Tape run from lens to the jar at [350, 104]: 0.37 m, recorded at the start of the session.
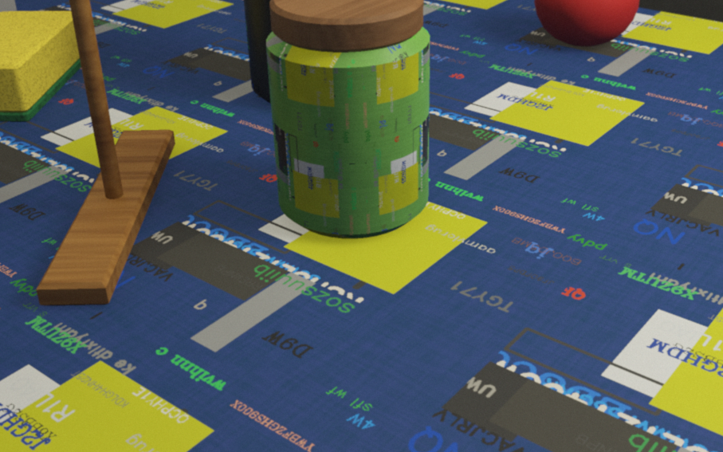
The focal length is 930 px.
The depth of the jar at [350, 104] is 0.37 m.
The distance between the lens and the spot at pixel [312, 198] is 0.397 m.
